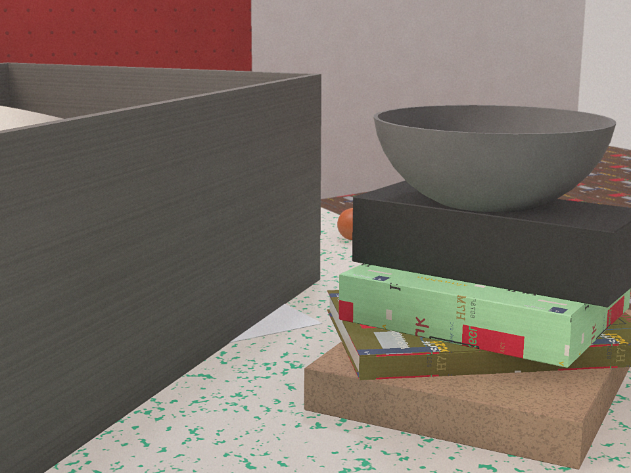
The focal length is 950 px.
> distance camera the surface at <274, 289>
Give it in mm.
About 919 mm
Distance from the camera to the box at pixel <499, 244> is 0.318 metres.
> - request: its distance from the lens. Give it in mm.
318 mm
